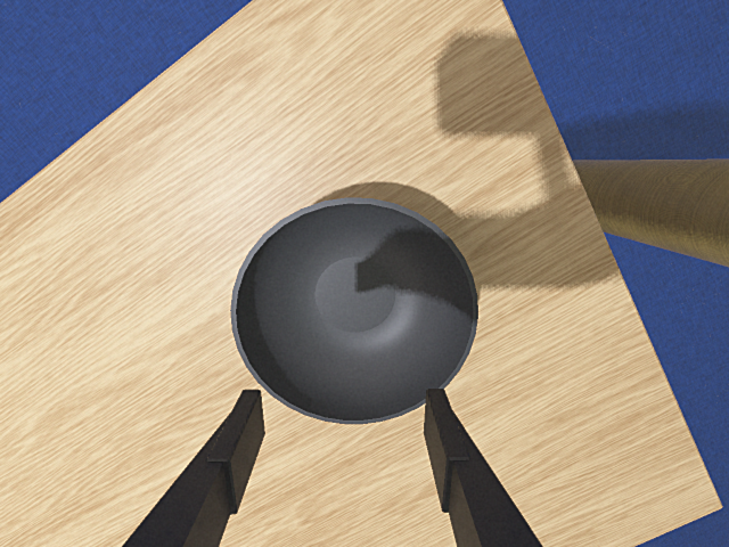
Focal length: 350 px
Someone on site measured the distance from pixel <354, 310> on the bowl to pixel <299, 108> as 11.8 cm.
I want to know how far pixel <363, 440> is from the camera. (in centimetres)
Roughly 25.1 cm
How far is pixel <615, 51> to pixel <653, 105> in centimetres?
Roughly 13.7 cm
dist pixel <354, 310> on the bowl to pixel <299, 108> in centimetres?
11.8 cm
